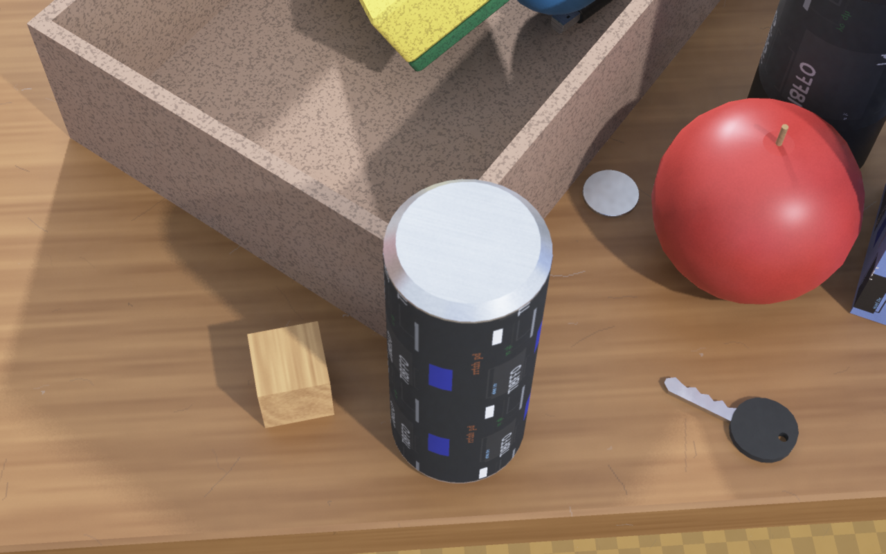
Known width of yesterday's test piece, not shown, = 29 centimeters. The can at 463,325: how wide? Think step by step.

Depth ≈ 41.8 cm
Endpoints: (386, 331), (540, 331)
Size in the image = 540 - 386 = 154 px
Focal length ≈ 1280 px
True size = depth × size in the image / focal length = 41.8 × 154 / 1280 = 5.0 cm
